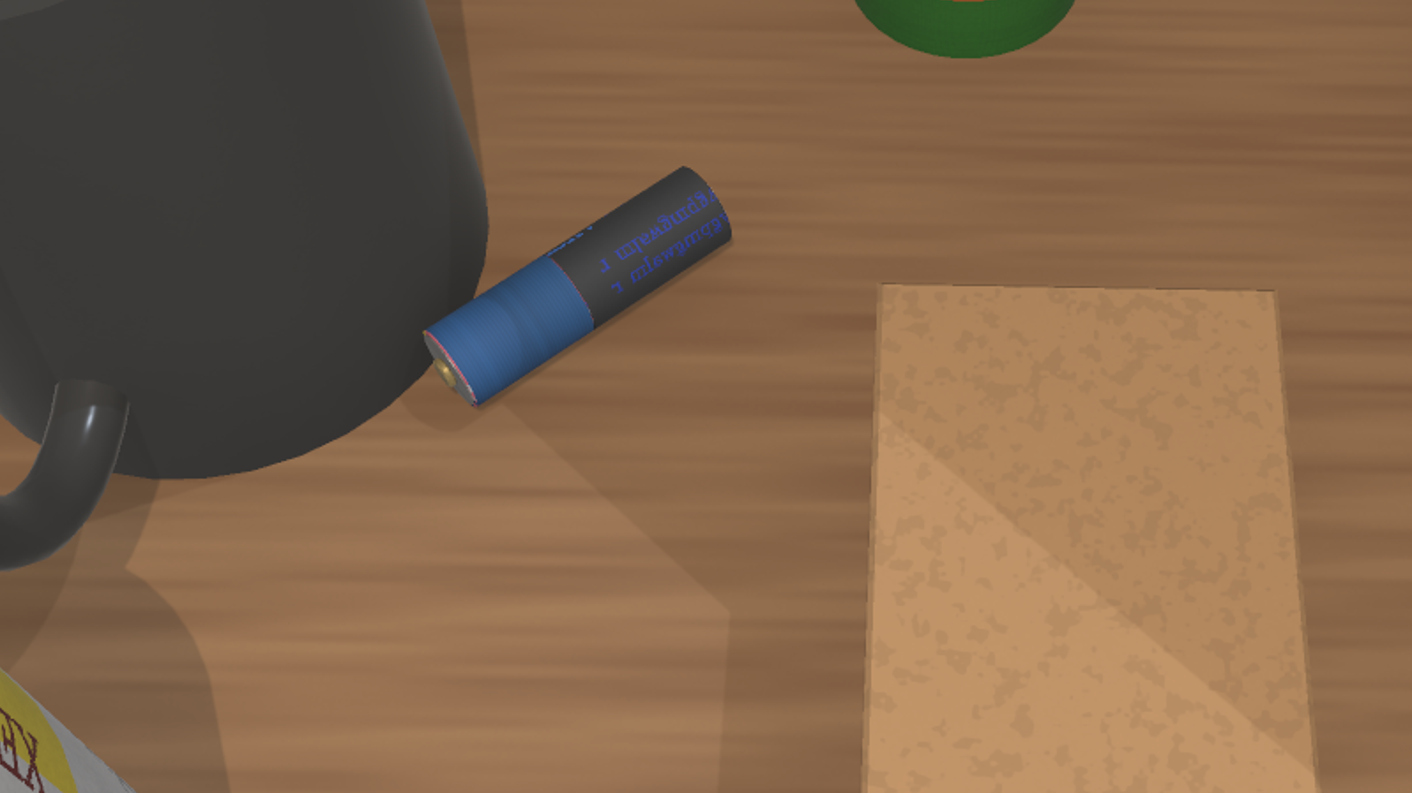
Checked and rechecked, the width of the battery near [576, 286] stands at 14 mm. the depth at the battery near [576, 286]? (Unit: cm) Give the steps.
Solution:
Physical size: about 1.4 cm (your figure)
Endpoints: (553, 248), (601, 321)
Size in the image = sqrt((601 - 553)^2 + (321 - 248)^2) = 87 px
Focal length: about 1930 px
Depth = focal length * physical size / size in the image = 1930 * 1.4 / 87 = 31.1 cm
